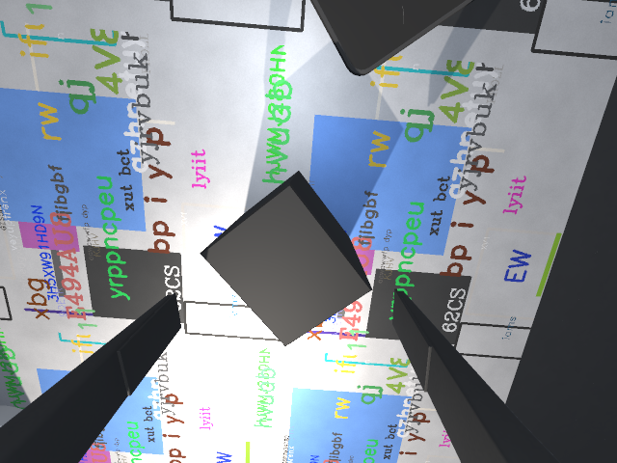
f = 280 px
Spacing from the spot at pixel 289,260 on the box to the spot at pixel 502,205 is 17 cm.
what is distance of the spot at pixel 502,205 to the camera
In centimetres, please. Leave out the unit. 20.3
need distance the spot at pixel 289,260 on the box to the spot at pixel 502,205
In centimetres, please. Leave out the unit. 17
